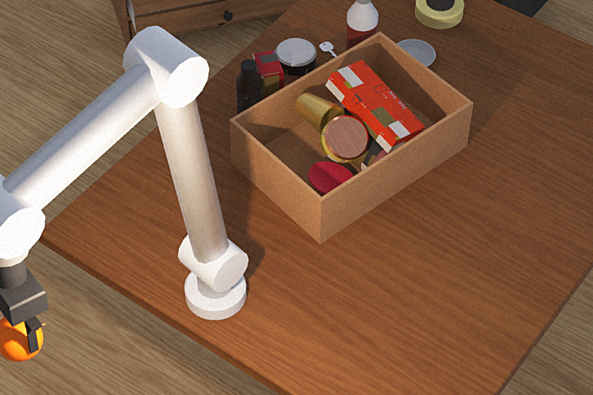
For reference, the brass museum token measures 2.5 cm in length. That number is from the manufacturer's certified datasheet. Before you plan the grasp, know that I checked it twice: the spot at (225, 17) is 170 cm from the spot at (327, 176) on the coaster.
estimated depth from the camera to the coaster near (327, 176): 299 cm.
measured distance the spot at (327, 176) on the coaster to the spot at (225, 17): 170 cm.
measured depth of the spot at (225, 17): 455 cm.
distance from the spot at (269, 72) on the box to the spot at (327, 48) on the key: 27 cm.
